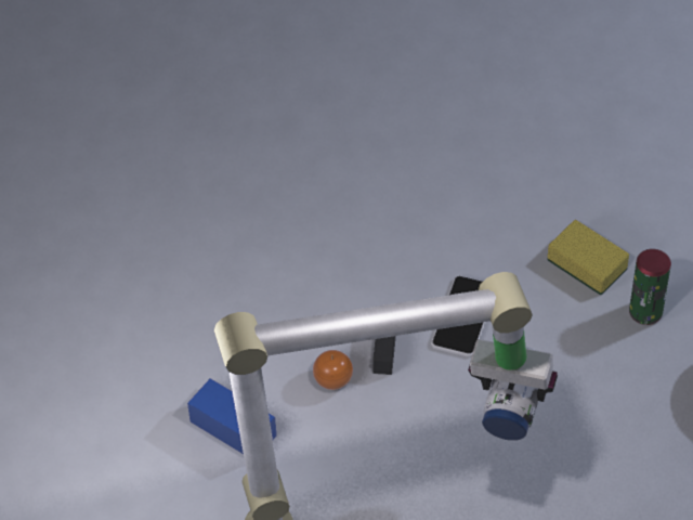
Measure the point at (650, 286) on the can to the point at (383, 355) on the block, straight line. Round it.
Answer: 0.4 meters
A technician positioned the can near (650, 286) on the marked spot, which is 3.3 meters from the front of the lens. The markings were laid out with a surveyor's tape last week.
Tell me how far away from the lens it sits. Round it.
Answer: 3.3 meters
